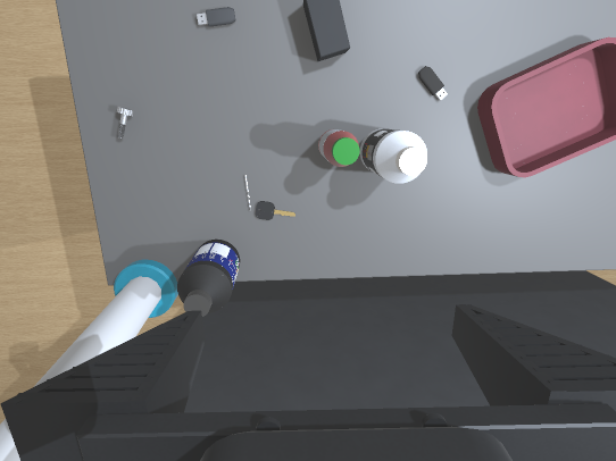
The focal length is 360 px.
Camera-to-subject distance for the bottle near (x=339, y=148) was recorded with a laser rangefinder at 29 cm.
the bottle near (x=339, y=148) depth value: 29 cm
